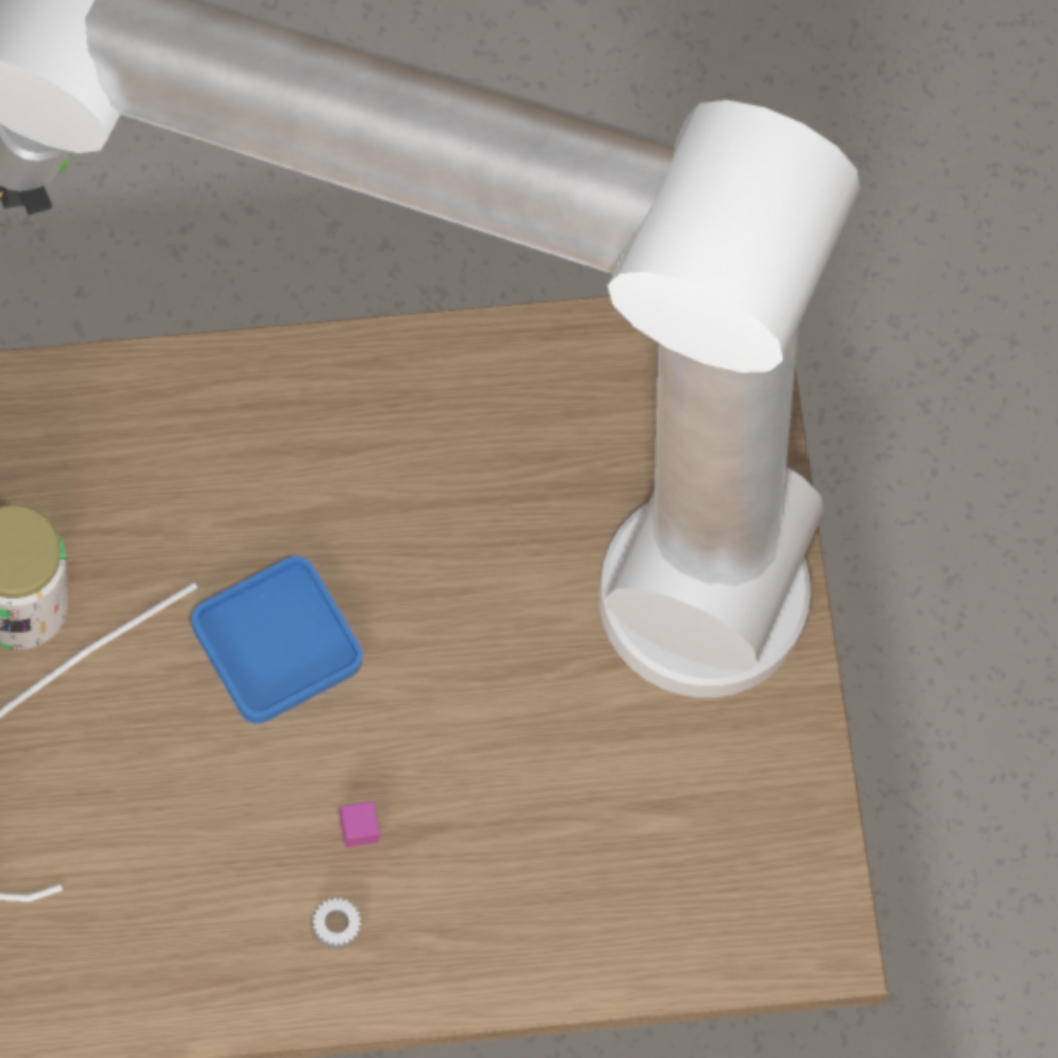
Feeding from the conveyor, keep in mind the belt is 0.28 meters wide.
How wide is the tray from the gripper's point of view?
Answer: Around 0.1 meters across.
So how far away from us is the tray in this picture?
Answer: Roughly 3.56 meters.
